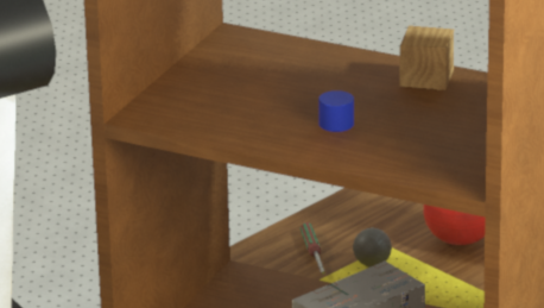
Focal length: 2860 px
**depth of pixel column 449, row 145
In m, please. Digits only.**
2.72

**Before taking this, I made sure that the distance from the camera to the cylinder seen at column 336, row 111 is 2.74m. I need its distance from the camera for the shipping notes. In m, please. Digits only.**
2.74

